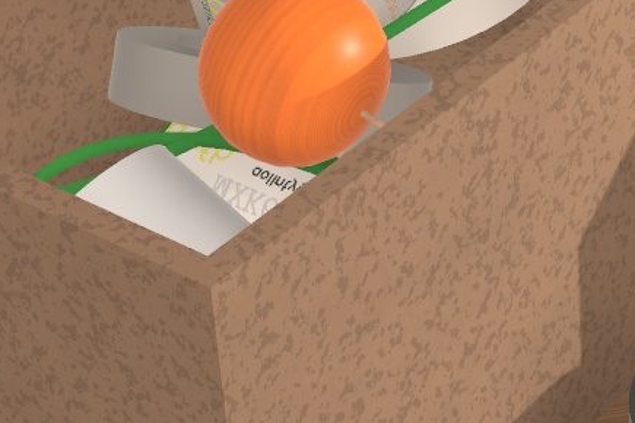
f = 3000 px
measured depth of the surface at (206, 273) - 844 mm.
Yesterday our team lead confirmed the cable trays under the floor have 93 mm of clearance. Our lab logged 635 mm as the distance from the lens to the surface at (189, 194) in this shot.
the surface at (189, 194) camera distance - 635 mm.
